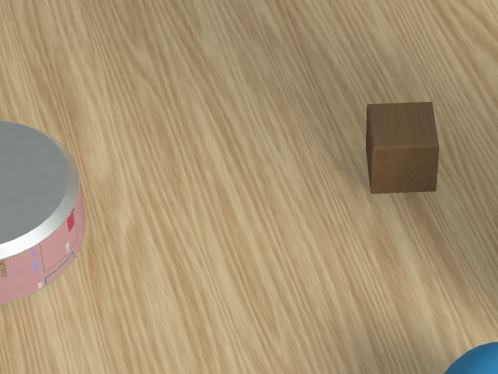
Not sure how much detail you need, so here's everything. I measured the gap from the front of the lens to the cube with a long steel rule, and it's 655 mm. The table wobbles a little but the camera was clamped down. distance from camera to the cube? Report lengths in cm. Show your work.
Depth ≈ 65.5 cm (given)
Answer: 65.5 cm
